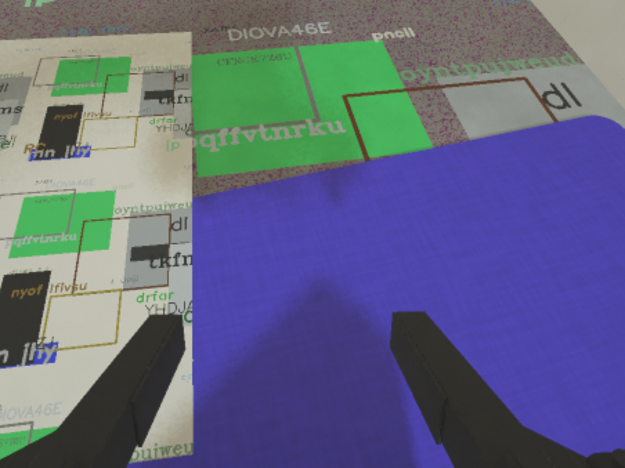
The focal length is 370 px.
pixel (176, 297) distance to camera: 18.5 centimeters
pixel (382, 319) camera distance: 19.2 centimeters
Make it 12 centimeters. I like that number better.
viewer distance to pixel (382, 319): 19.2 centimeters
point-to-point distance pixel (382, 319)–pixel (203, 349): 9 centimeters
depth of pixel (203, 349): 17.5 centimeters
